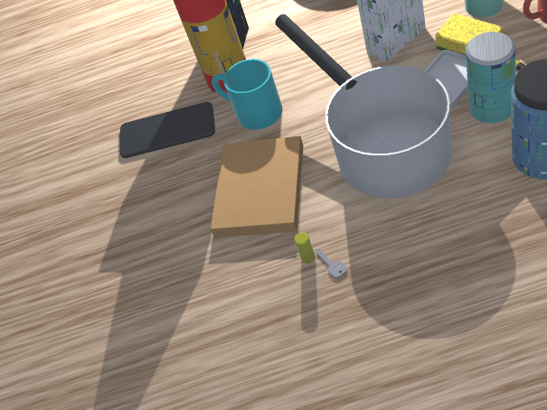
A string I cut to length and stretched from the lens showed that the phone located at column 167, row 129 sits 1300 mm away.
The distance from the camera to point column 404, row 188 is 1105 mm.
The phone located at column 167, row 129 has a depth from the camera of 1300 mm.
